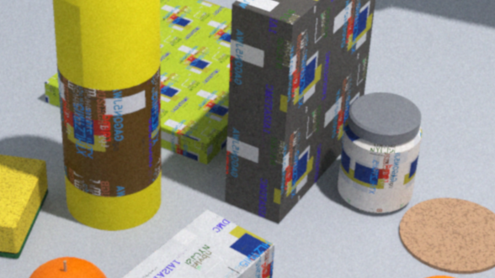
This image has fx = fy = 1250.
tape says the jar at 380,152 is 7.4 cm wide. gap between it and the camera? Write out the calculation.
True size ≈ 7.4 cm (as stated)
Opposite edges: (342, 148), (417, 156)
Size in pixels = sqrt((417 - 342)^2 + (156 - 148)^2) = 75 px
Distance from the camera = focal length * true size / size in pixels = 1250 * 7.4 / 75 = 123.3 cm
